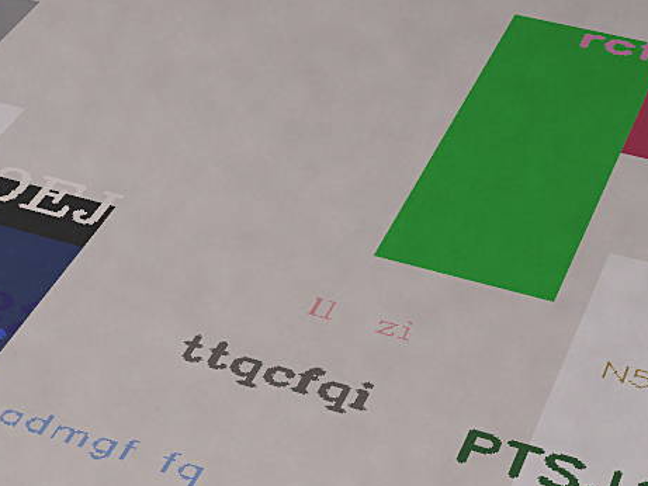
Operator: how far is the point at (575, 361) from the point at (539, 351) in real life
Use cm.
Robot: 0.5 centimeters
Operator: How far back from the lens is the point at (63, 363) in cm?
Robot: 28.8 centimeters
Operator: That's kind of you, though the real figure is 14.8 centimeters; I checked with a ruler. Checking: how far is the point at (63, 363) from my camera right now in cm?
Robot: 14.8 centimeters
